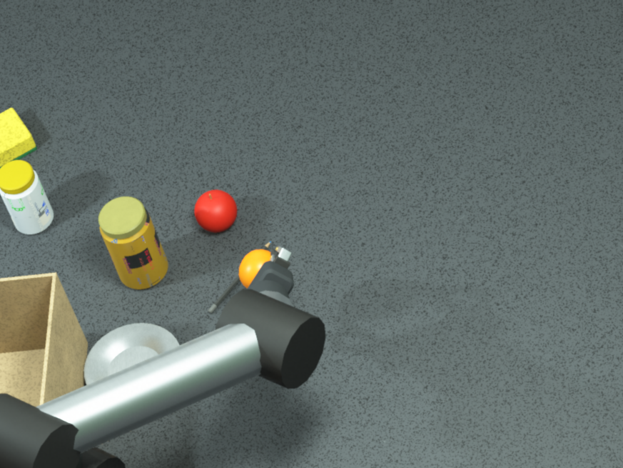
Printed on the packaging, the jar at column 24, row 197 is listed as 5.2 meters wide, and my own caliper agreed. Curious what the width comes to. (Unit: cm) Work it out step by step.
5.2 meters can't be right, so I'll go by the picture.
Depth ≈ 431.8 cm
Edges: (6, 205), (43, 188)
Span in pixels = √((43 - 6)² + (205 - 188)²) = 41 px
Focal length ≈ 2930 px
Physical span = depth × span in pixels / focal length = 431.8 × 41 / 2930 = 6.0 cm
